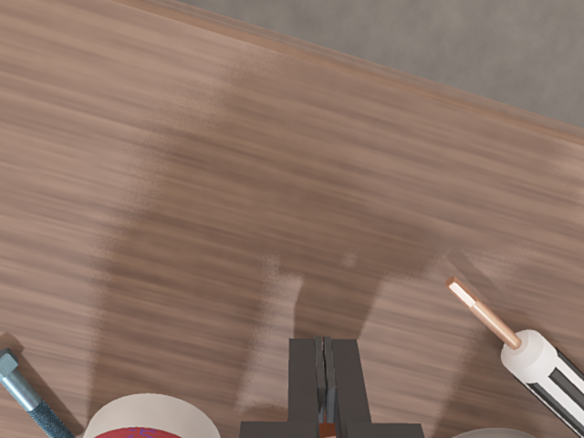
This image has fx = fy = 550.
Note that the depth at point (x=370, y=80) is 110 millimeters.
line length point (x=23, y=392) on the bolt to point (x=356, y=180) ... 96 millimeters
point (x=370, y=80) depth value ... 110 millimeters
